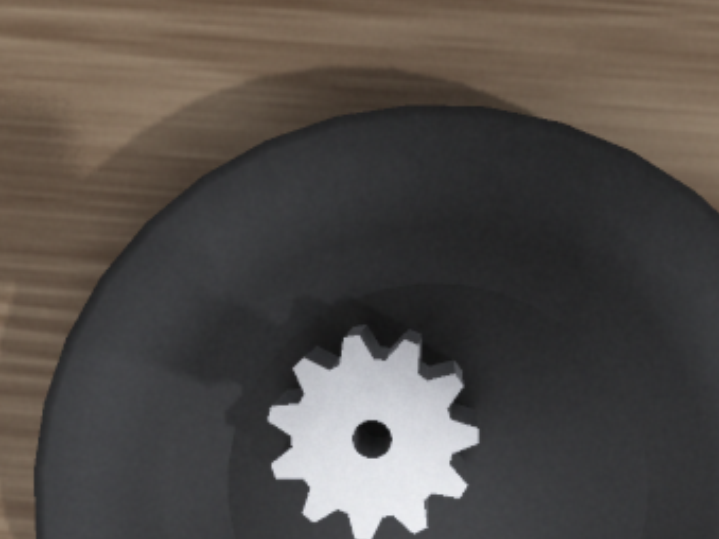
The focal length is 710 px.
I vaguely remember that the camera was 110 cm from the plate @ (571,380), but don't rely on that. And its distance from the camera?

approximately 19.4 cm

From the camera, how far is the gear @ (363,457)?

approximately 18.4 cm

